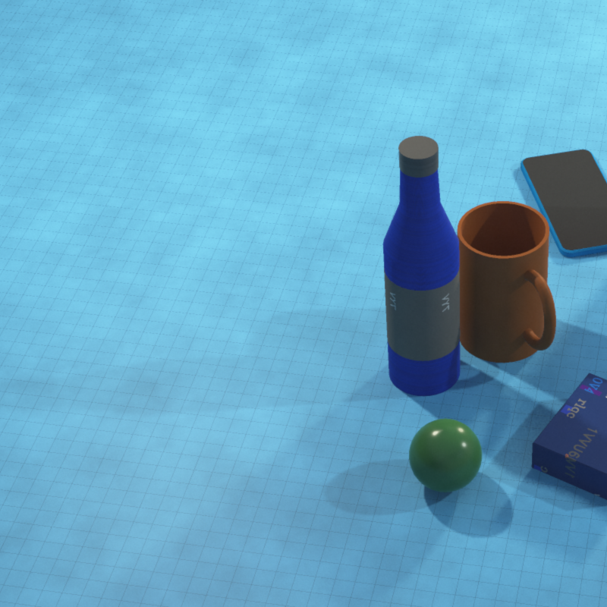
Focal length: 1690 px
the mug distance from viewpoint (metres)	1.37
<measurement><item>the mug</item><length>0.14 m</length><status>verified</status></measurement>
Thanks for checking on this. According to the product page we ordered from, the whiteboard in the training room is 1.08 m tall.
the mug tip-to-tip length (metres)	0.14
